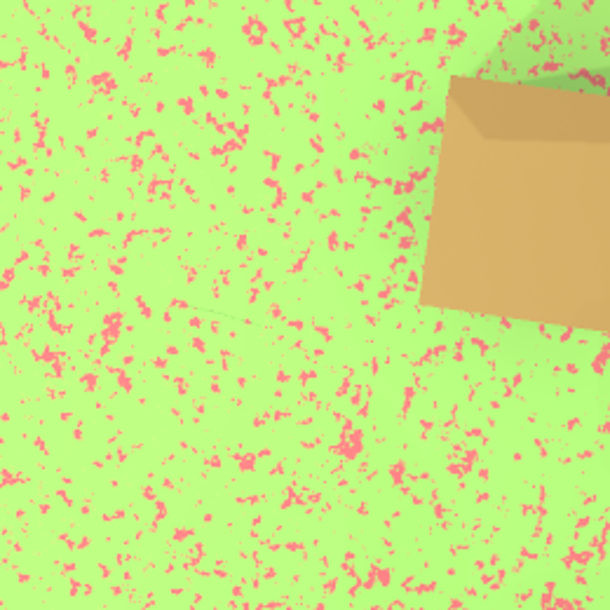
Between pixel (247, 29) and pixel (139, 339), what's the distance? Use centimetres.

8.5 cm

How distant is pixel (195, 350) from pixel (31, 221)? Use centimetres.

5.4 cm

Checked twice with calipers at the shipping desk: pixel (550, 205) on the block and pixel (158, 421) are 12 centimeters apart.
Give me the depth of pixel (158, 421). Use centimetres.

23.5 cm

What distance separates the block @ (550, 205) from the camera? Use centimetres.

16.4 cm

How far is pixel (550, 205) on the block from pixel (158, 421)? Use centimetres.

12 cm

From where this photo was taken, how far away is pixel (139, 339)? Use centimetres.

23.2 cm

